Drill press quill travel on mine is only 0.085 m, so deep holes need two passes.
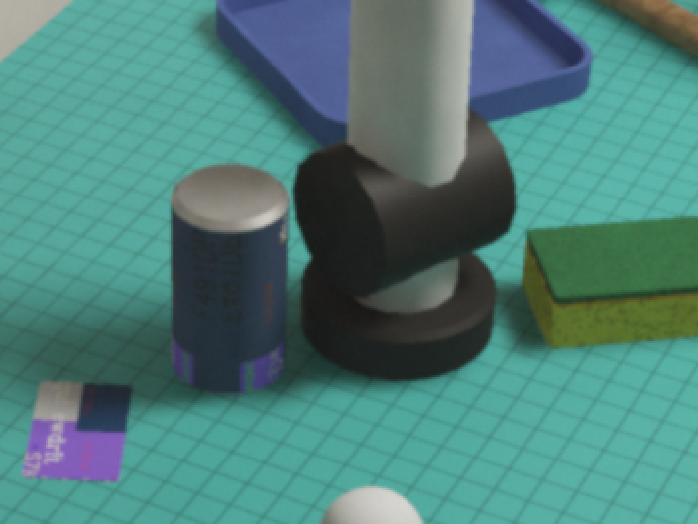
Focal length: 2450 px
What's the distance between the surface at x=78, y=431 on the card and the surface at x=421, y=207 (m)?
0.23
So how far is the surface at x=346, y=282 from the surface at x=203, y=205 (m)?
0.11
